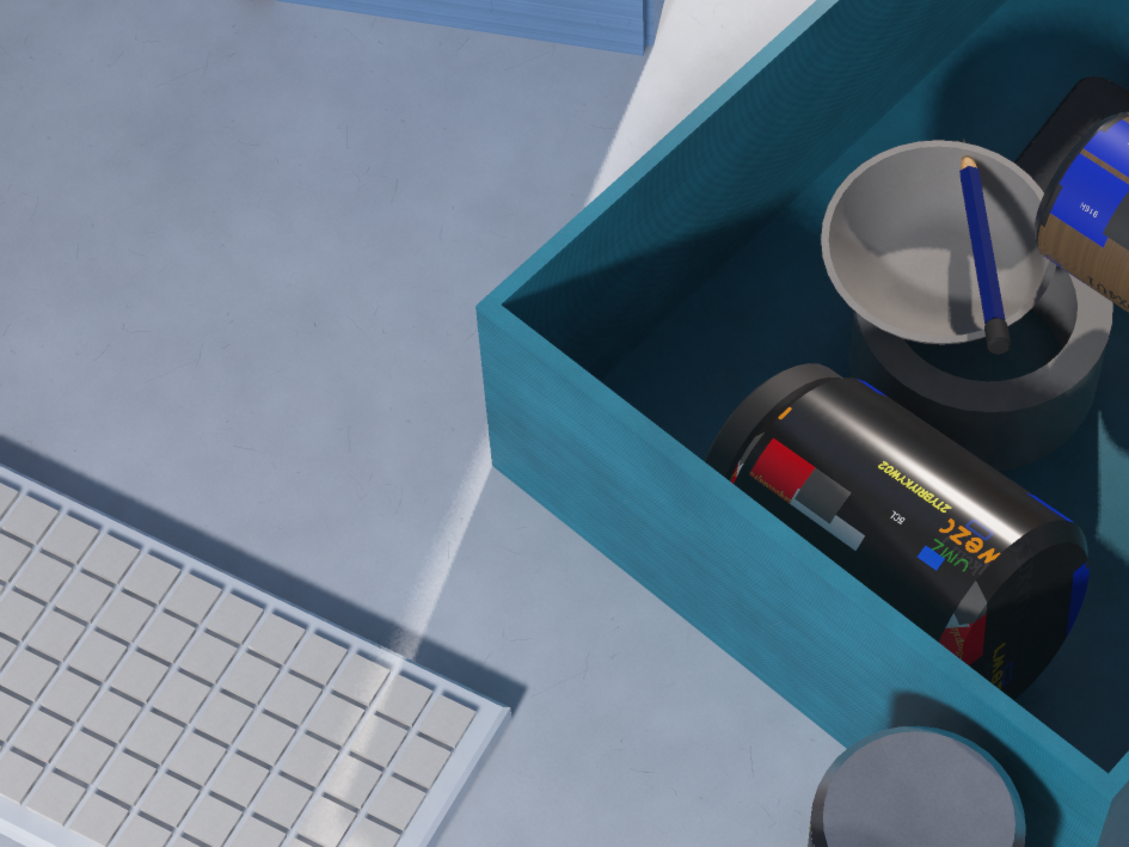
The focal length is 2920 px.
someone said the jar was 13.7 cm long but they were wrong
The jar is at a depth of 106.8 cm.
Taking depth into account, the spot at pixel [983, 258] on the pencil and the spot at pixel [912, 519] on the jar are 12.5 cm apart.
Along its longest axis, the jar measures 15.1 cm.
